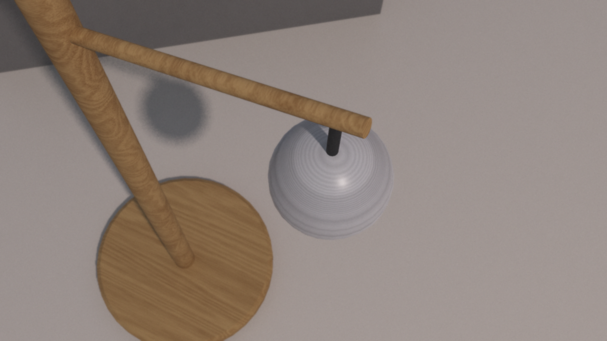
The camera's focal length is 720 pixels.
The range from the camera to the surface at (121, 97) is 0.528 metres.
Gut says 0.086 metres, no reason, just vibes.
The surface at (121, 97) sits 0.528 metres from the camera.
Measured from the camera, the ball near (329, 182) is 0.196 metres away.
